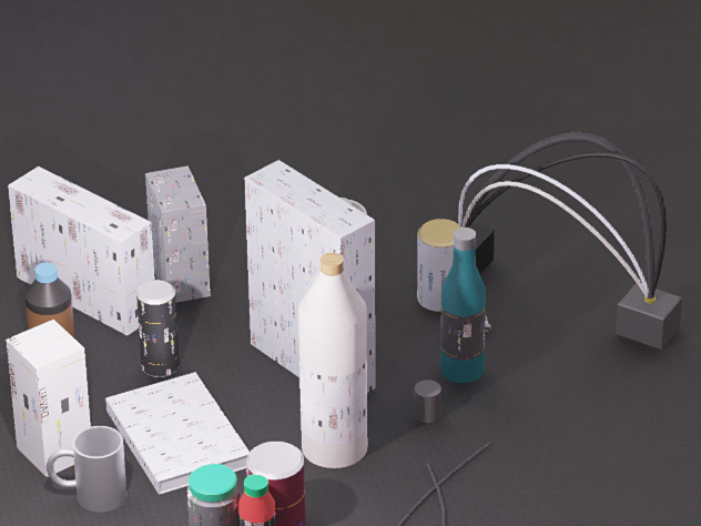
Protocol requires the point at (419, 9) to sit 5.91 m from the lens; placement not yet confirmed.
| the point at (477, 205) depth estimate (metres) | 4.11 |
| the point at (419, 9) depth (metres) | 4.78 |
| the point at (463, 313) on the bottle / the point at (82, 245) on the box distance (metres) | 0.55 |
